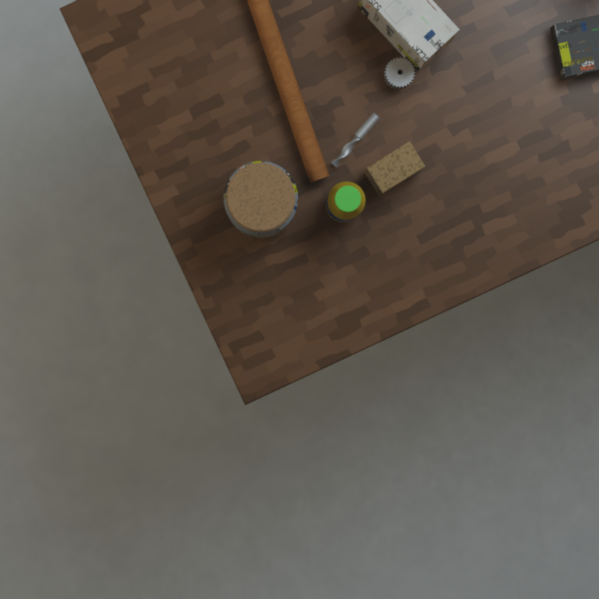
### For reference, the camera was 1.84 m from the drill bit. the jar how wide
0.09 m

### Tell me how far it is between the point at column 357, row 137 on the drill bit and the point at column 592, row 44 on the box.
0.3 m

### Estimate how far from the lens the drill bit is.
1.84 m

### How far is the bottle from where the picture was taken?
1.74 m

